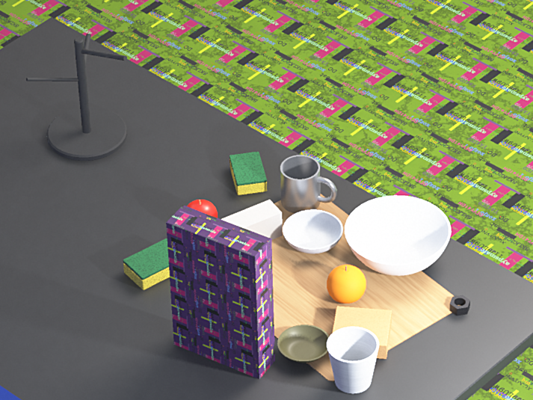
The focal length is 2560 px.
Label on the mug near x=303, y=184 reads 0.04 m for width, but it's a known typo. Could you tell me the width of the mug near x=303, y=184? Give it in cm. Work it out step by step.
Depth ≈ 463.0 cm
Edge pixels: (281, 187), (325, 178)
Size in the image = √((325 − 281)² + (187 − 178)²) = 45 px
True size = depth × size in the image / focal length = 463.0 × 45 / 2560 = 8.1 cm
